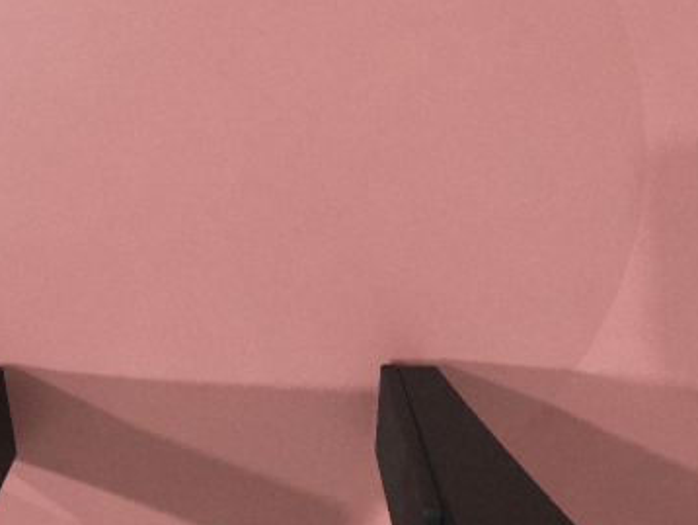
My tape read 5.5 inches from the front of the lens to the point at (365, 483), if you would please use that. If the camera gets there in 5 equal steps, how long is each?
1.1 inches
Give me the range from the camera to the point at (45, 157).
approximately 4 inches
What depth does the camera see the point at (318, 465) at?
approximately 5.4 inches
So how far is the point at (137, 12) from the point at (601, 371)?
approximately 4 inches
